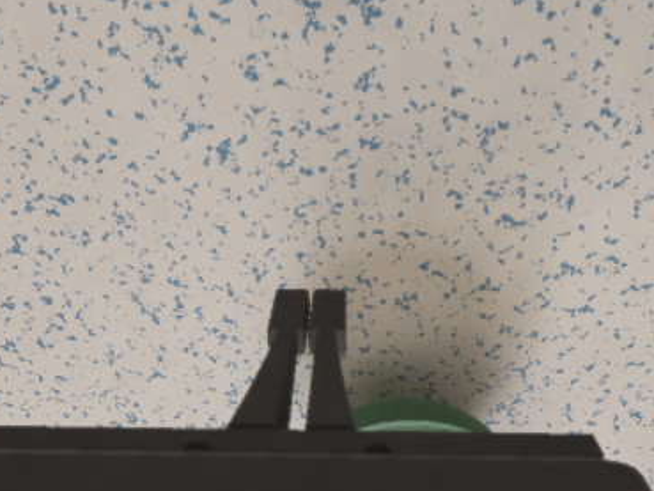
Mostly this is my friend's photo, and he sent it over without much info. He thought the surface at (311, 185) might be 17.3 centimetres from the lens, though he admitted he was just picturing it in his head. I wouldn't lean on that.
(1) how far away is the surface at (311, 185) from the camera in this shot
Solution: The camera is 19.7 centimetres from the surface at (311, 185).
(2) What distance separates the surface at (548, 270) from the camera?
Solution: Estimated at 20.7 centimetres.
